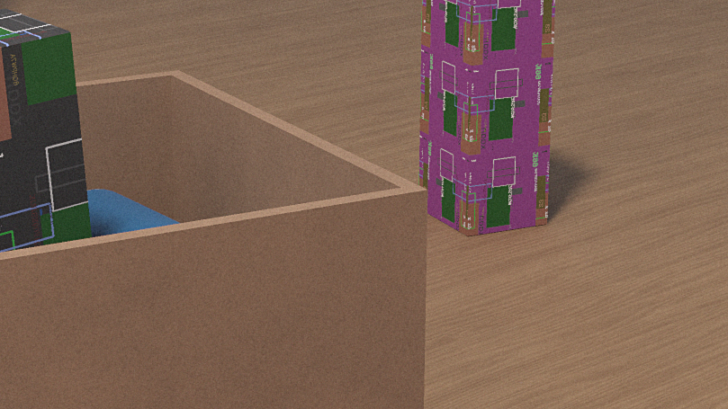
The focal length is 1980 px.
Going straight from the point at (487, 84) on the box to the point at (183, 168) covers 0.312 m.
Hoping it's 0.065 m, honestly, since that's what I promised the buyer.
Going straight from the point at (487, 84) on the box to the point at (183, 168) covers 0.312 m.
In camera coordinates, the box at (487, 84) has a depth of 1.34 m.
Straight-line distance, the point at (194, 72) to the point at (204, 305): 0.996 m.
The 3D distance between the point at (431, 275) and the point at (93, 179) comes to 0.288 m.
